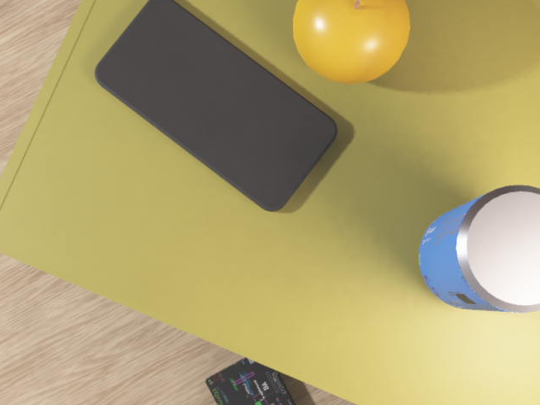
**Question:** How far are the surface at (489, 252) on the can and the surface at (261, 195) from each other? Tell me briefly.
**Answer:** About 16.9 cm.

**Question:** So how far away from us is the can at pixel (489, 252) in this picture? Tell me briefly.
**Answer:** 44 cm.

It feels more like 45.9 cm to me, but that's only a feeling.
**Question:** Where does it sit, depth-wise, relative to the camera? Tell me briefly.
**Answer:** 44 cm from the camera.

